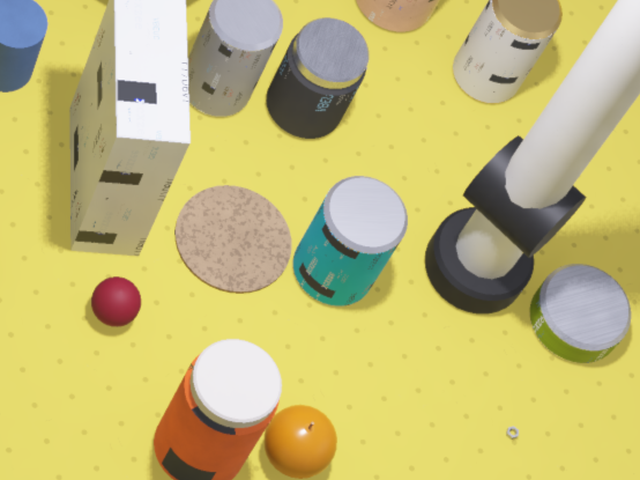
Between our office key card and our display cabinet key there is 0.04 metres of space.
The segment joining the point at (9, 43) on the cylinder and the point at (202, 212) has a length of 0.23 metres.
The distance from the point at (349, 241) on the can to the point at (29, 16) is 0.34 metres.
